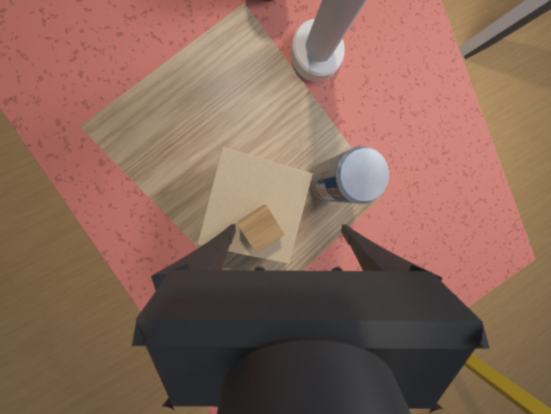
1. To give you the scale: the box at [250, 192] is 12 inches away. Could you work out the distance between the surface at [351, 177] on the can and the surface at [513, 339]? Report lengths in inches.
106.3 inches.
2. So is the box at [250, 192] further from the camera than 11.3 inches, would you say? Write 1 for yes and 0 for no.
1
